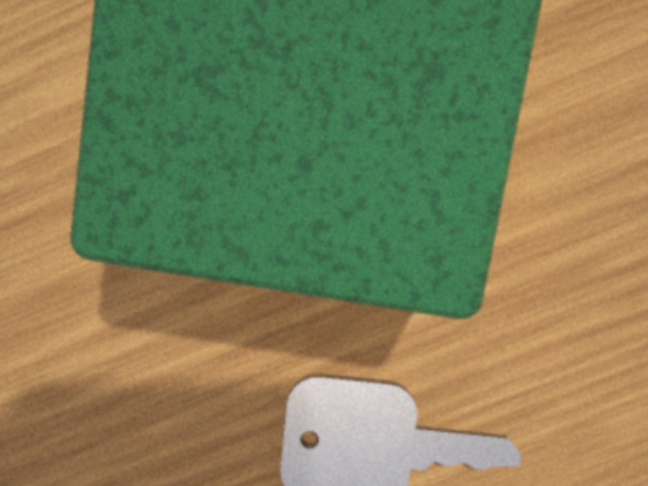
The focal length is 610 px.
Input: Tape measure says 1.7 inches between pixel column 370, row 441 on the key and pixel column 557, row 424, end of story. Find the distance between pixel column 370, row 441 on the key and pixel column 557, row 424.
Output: 1.7 inches
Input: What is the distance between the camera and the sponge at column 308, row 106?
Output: 3.5 inches
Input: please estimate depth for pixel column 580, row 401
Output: 5.4 inches
